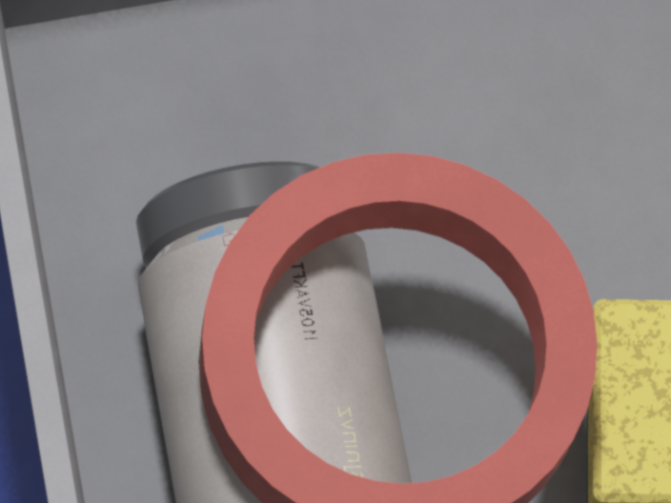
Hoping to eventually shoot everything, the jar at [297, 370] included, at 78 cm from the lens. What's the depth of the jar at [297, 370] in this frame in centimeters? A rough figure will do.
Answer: approximately 109 cm
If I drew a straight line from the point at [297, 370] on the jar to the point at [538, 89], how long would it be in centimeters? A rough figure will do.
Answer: approximately 14 cm
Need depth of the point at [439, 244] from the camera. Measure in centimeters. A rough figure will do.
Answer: approximately 117 cm
